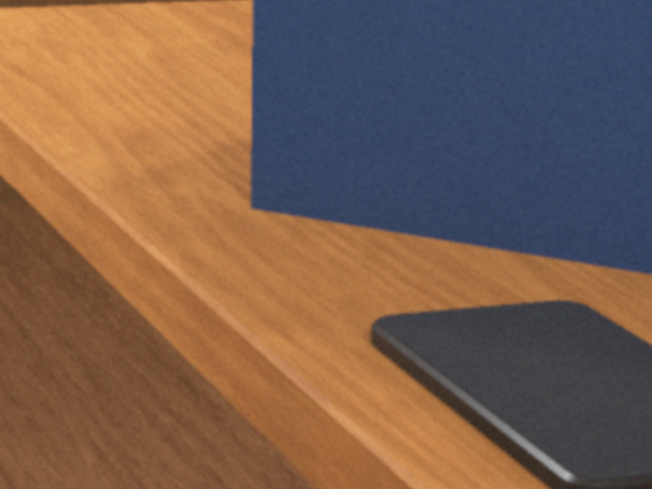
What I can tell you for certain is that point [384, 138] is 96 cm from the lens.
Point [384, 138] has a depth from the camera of 96 cm.
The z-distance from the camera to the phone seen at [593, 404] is 72 cm.
